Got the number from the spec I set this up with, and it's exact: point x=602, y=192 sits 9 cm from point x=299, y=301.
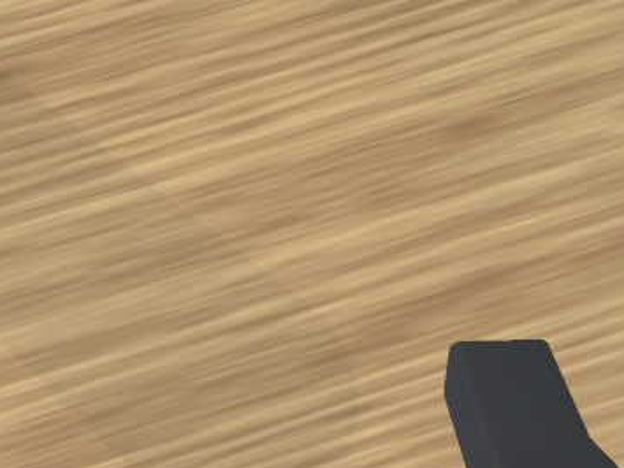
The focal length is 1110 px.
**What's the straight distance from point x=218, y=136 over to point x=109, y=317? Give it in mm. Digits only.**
62

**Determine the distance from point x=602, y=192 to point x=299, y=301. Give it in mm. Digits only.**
90

